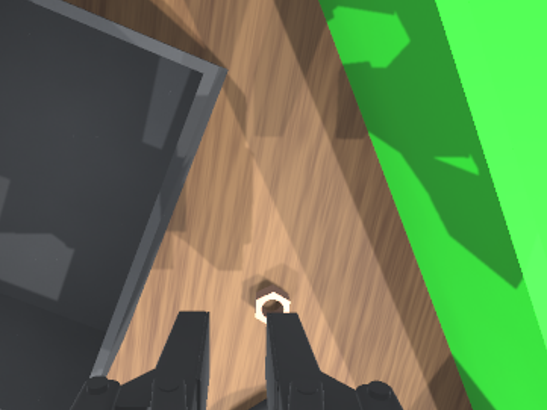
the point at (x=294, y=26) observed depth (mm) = 157
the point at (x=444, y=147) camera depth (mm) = 99
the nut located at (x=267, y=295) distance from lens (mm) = 176
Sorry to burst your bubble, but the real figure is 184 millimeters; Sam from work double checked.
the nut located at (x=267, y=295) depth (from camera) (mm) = 184
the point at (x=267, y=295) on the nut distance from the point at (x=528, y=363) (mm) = 94
